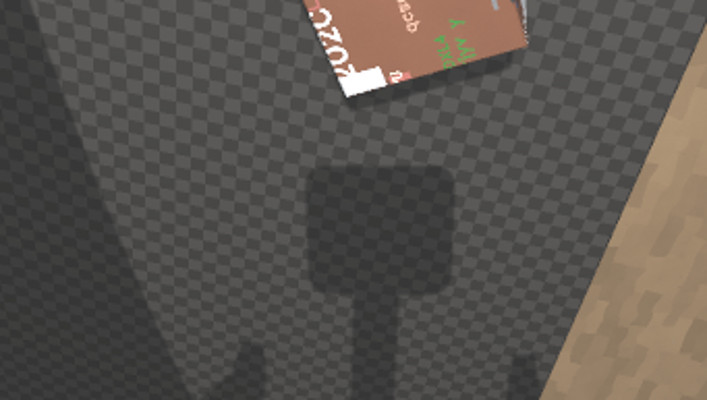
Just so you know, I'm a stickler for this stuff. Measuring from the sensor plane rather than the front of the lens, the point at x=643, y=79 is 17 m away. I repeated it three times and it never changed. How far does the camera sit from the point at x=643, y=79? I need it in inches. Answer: Roughly 17.3 inches. The 17 m figure must have the wrong number or unit.
